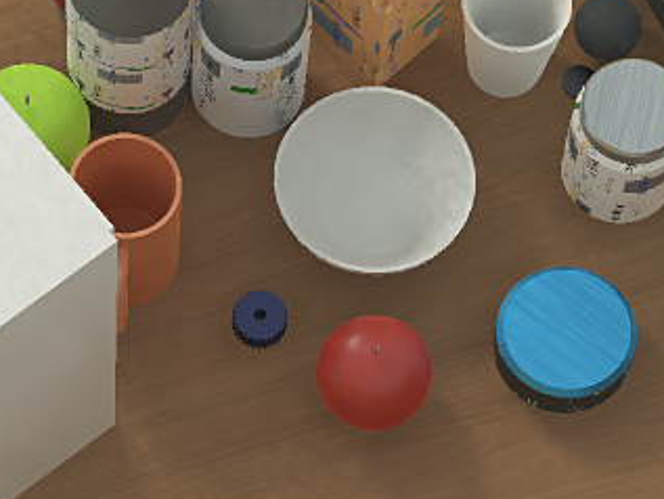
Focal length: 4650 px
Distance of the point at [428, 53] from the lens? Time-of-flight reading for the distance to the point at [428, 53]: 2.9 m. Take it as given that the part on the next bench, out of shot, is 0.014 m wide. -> 2.9 m
